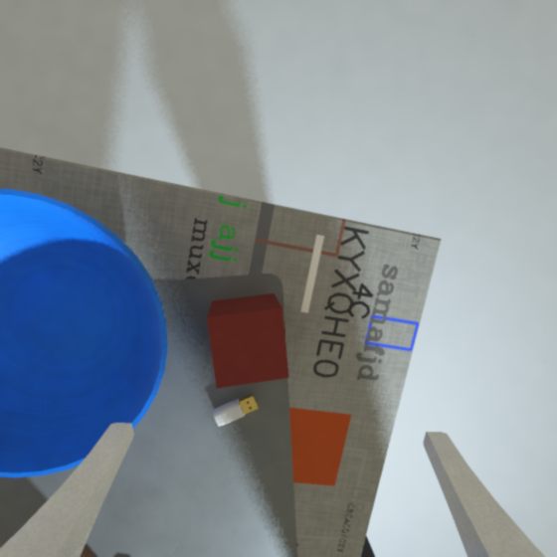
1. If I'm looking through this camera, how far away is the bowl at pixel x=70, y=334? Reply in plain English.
It's roughly 25 cm from the lens.
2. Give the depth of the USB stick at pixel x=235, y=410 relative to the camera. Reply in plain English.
Approximately 26.8 cm.
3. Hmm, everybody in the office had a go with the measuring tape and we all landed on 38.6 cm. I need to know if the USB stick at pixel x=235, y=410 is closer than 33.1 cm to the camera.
Nope.
